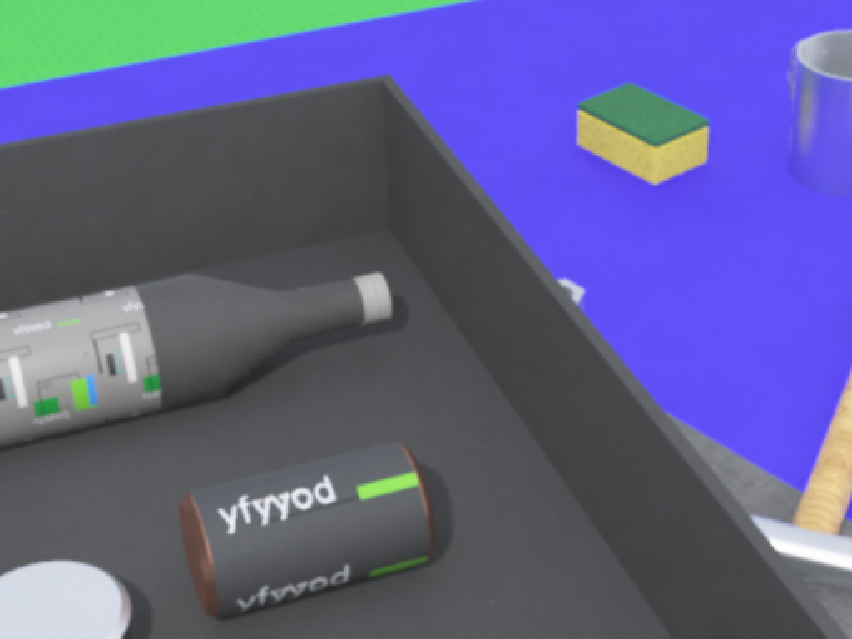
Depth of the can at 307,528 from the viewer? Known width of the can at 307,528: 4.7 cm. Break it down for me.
Actual size: about 4.7 cm (as stated)
Endpoints: (293, 466), (323, 589)
Apparent size = sqrt((323 - 293)^2 + (589 - 466)^2) = 127 px
Focal length: about 1770 px
Distance from the camera = focal length * actual size / apparent size = 1770 * 4.7 / 127 = 65.5 cm
